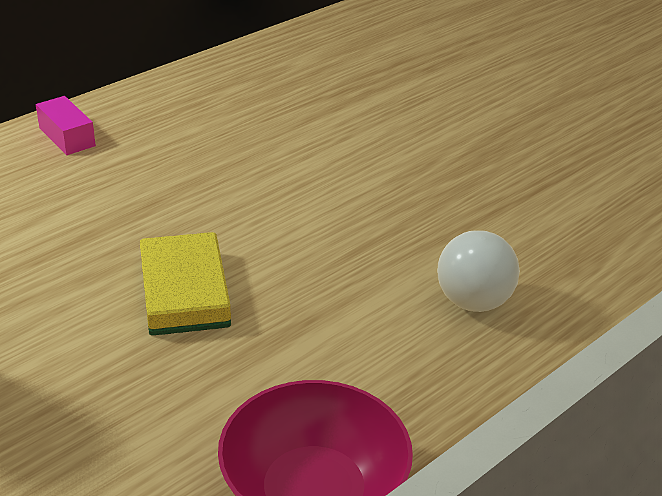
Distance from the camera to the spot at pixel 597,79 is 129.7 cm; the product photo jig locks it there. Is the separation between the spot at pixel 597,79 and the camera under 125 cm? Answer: No
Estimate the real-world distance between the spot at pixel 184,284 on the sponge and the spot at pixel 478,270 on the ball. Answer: 25.3 cm
